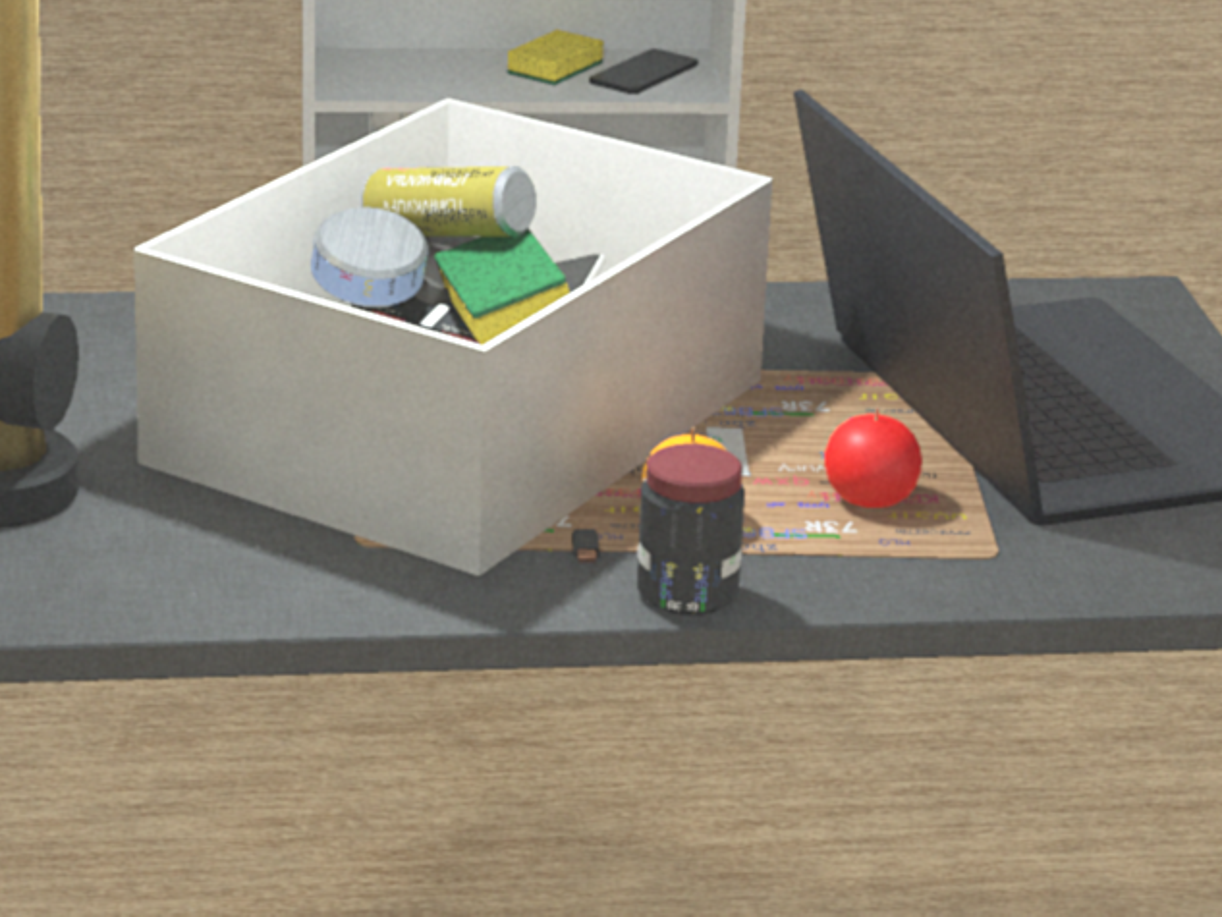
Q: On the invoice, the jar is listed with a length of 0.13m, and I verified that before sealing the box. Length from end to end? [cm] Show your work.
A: True span = 13.0 cm (from the question)
So the length is 13.0 cm.
